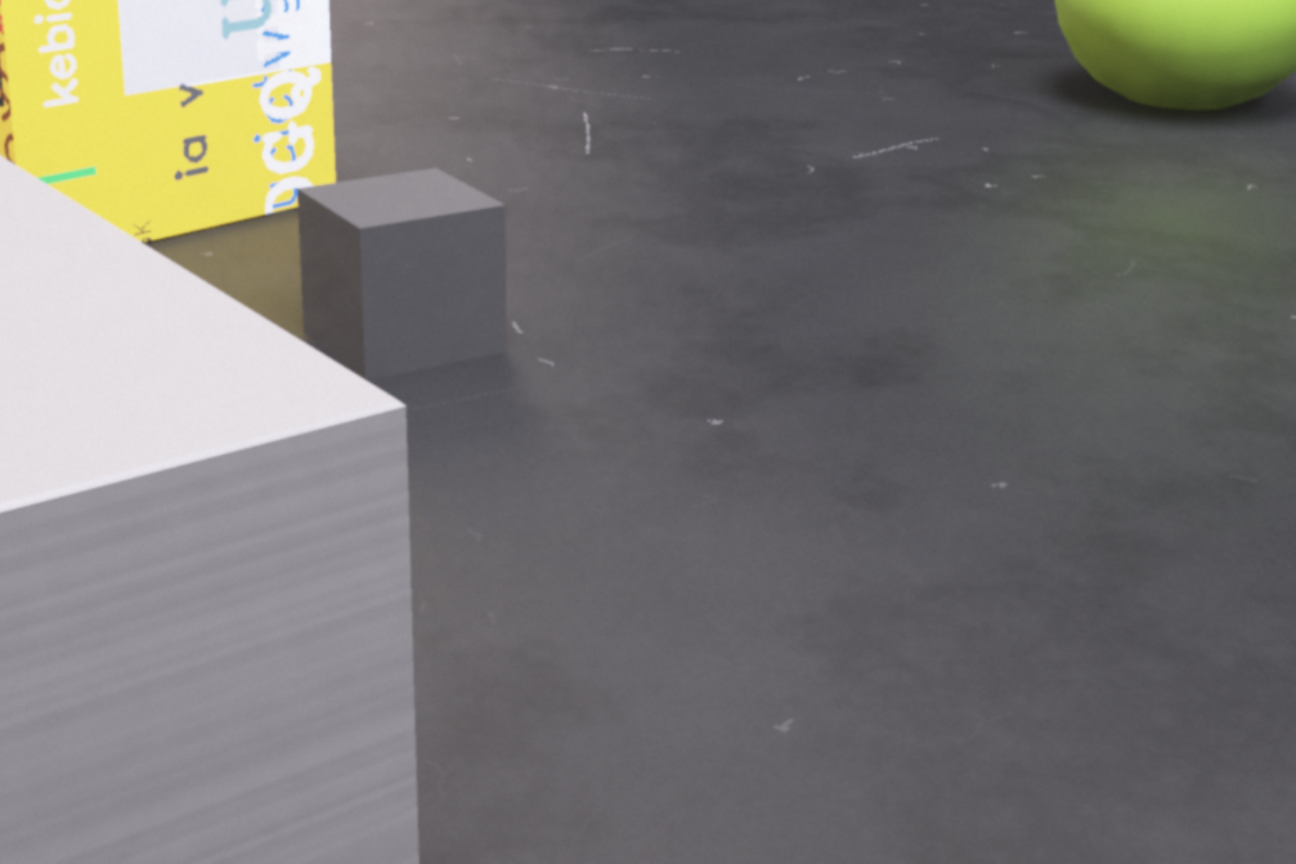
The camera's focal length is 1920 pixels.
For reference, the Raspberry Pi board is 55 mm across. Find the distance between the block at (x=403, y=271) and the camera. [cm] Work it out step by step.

Real size: about 3.2 cm
Endpoints: (302, 278), (505, 269)
Size in pixels = sqrt((505 - 302)^2 + (278 - 269)^2) = 203 px
Distance = focal length * real size / size in pixels = 1920 * 3.2 / 203 = 30.3 cm
